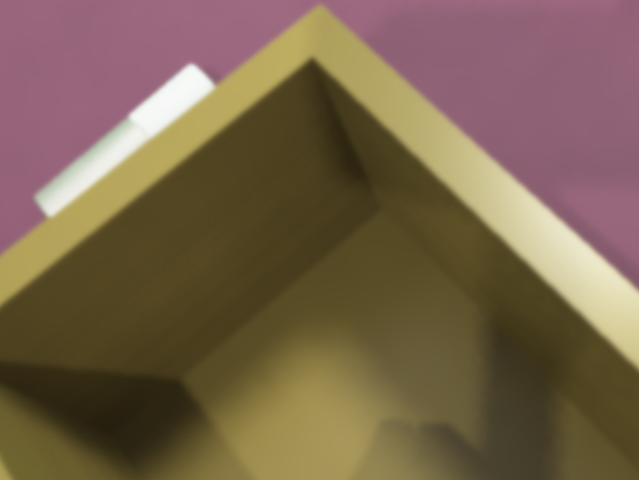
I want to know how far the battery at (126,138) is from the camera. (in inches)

8.9

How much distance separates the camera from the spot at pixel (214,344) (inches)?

8.1

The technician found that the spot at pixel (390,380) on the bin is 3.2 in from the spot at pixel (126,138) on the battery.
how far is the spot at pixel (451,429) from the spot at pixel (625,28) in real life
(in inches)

3.9

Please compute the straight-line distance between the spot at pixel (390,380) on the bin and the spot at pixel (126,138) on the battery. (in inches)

3.2

